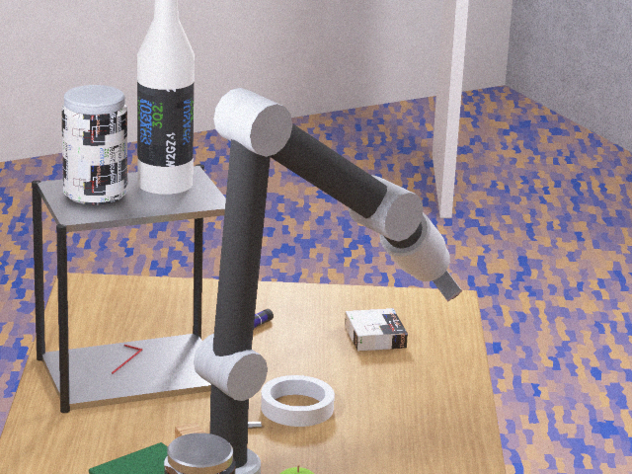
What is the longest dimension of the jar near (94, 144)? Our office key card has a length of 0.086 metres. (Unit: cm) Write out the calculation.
Depth ≈ 234.3 cm
Endpoints: (94, 85), (94, 203)
Span in the image = 203 − 85 = 118 px
Focal length ≈ 1760 px
Real span = depth × span in the image / focal length = 234.3 × 118 / 1760 = 15.7 cm
